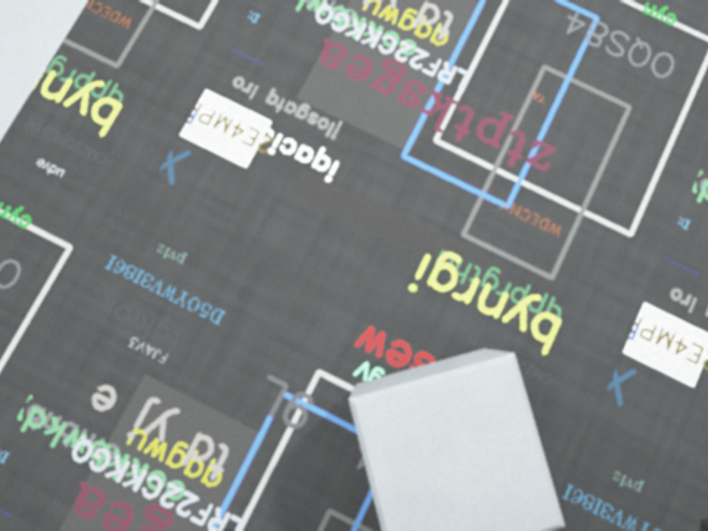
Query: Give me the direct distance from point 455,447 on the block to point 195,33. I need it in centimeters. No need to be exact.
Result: Approx. 16 centimetres.
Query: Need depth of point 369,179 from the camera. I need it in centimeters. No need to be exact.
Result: Approx. 18 centimetres.
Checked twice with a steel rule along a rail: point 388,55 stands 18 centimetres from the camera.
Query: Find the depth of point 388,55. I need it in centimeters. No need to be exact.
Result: 18 centimetres.
